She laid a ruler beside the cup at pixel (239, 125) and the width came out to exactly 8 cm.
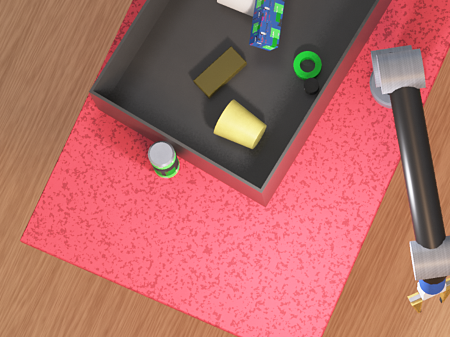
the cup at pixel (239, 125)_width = 8 cm.
